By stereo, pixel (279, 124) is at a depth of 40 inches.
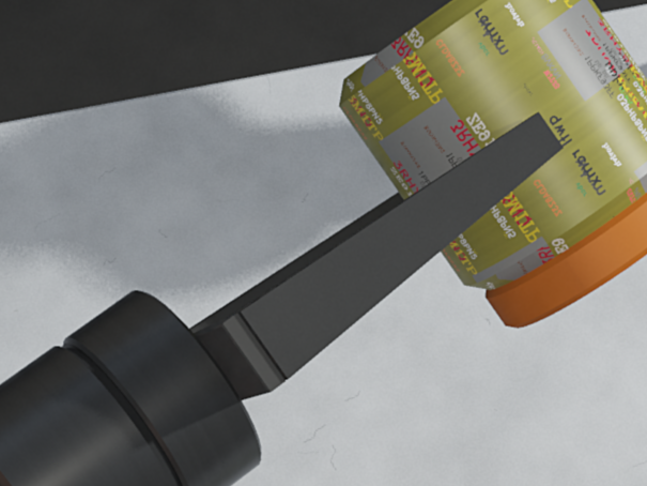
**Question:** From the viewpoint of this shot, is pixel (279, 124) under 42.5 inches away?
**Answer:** Yes

